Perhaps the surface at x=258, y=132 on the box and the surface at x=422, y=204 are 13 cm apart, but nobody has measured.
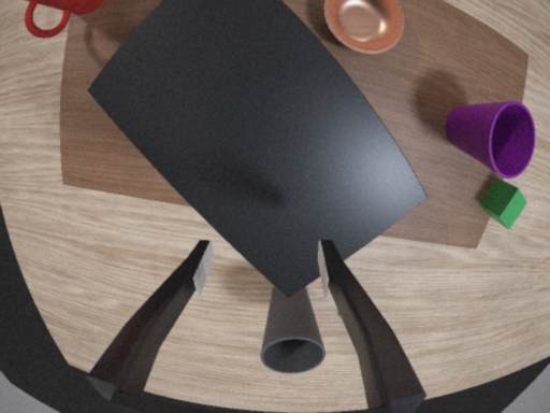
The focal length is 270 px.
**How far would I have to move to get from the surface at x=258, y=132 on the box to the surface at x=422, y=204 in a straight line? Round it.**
23 cm

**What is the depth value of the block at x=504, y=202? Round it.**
26 cm

